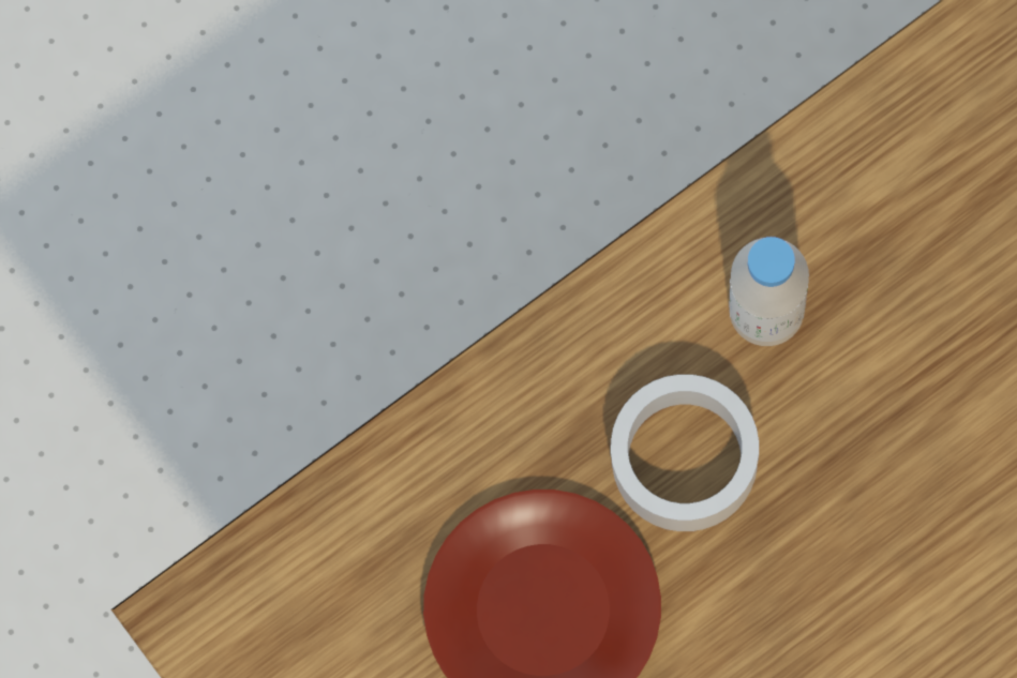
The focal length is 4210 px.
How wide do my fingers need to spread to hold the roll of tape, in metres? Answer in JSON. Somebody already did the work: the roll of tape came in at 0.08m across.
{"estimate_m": 0.08}
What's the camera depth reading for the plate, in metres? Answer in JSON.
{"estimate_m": 2.32}
